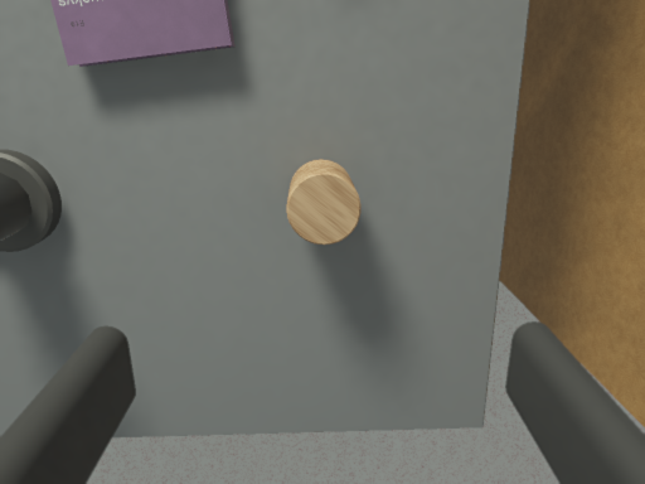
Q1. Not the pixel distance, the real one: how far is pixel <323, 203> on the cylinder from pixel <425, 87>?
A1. 5.7 inches

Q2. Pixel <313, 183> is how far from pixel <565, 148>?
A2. 19.7 inches

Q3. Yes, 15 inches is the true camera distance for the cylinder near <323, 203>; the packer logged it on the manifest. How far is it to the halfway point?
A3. 7.5 inches

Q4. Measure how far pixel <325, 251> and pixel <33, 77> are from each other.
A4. 11.6 inches

